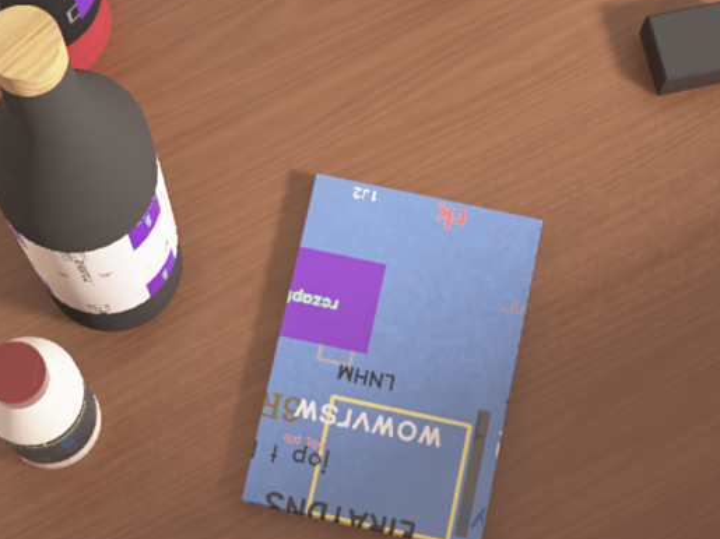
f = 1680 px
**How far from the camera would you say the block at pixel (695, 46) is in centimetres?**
93.6 cm

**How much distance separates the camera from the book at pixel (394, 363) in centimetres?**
89.4 cm

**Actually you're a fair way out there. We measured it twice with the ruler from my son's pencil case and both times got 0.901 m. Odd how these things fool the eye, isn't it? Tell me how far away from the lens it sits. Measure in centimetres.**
90.1 cm

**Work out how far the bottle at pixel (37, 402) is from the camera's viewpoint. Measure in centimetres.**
79.5 cm

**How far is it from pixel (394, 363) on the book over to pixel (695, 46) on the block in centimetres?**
24.6 cm

